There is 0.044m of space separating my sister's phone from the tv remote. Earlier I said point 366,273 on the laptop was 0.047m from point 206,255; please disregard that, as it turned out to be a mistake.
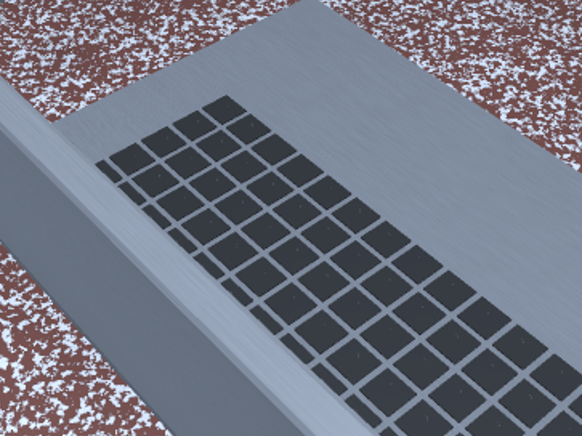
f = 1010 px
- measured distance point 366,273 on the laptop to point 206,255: 0.07m
